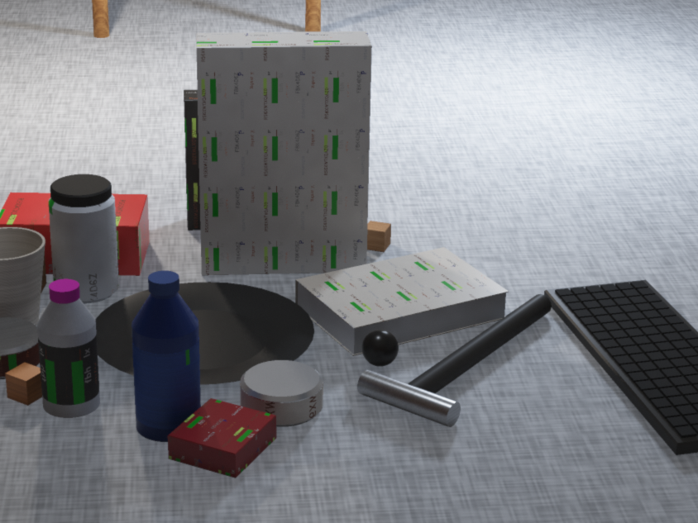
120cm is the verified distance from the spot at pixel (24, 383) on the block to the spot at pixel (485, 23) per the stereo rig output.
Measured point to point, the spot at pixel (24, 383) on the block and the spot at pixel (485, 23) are 120cm apart.
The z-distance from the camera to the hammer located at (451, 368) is 129cm.
